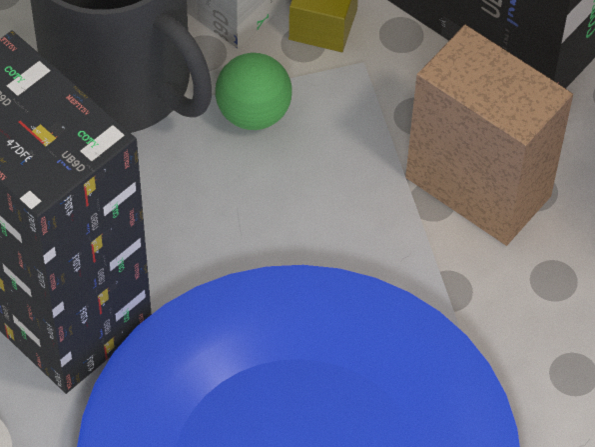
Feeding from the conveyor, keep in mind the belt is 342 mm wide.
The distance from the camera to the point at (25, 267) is 1042 mm.
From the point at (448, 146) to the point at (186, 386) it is 187 mm.
